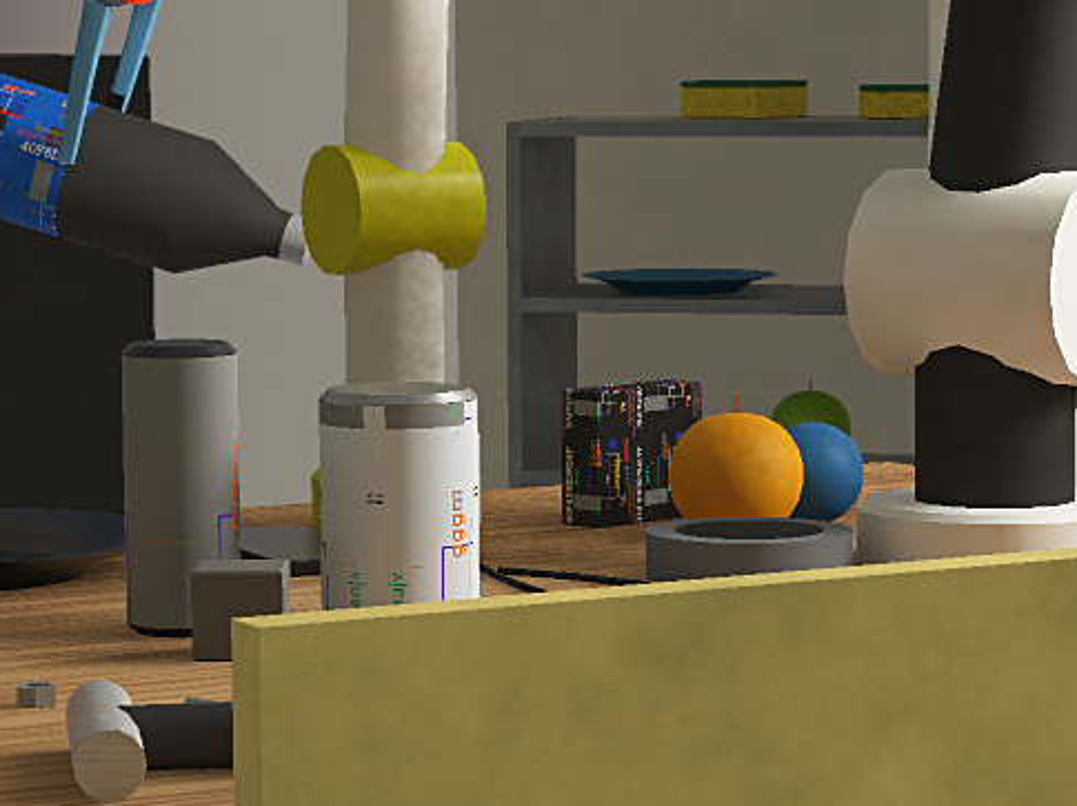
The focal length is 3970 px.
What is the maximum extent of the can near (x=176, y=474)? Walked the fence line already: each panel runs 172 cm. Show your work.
Depth ≈ 181.2 cm
Endpoints: (180, 340), (180, 636)
Size in the image = 636 - 340 = 296 px
True size = depth · size in the image / focal length = 181.2 · 296 / 3970 = 13.5 cm
